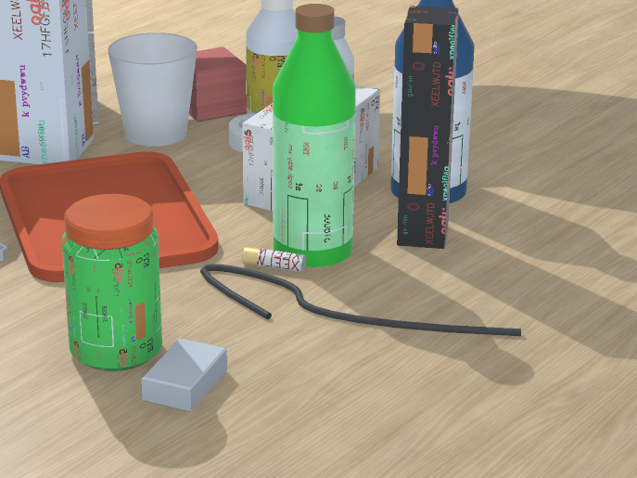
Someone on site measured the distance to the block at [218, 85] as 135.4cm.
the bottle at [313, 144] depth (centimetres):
109.7
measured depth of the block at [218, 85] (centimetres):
135.4
